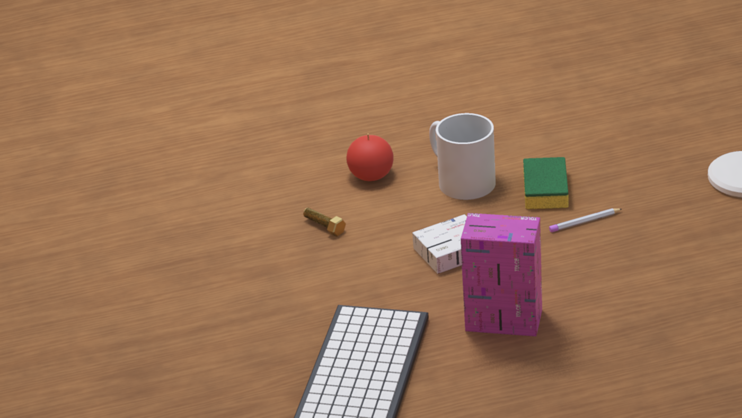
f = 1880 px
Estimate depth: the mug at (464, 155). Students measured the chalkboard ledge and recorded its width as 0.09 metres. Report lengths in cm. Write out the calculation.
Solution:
Actual size ≈ 13.2 cm
Edges: (460, 113), (464, 199)
Size in pixels = √((464 − 460)² + (199 − 113)²) = 86 px
Depth = focal length × actual size / size in pixels = 1880 × 13.2 / 86 = 288.6 cm
